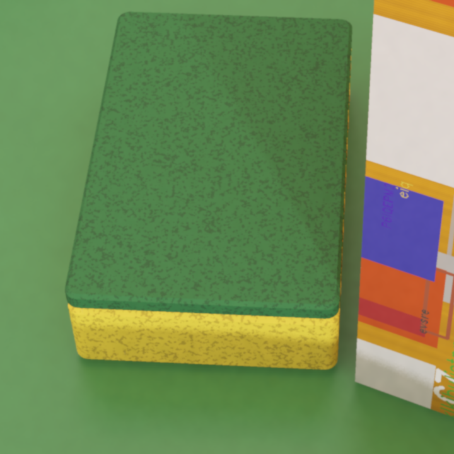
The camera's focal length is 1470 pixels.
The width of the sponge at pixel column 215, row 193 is 2.9 inches.
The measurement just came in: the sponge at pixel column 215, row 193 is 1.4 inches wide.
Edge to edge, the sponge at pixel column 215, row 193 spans 1.4 inches.
